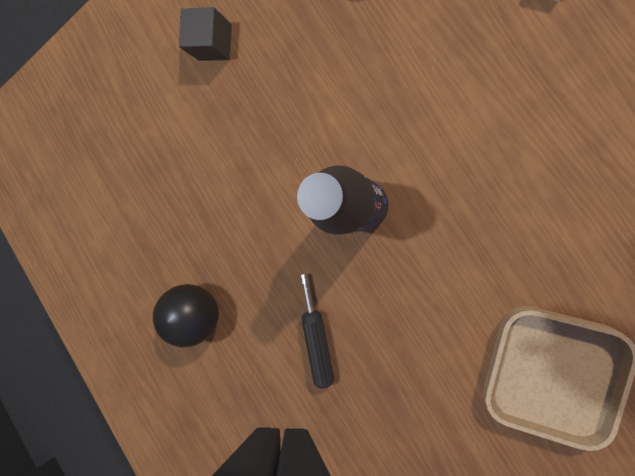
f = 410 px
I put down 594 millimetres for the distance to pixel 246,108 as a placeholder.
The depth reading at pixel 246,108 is 451 millimetres.
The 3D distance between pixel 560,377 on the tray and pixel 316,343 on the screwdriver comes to 232 millimetres.
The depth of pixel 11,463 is 1339 millimetres.
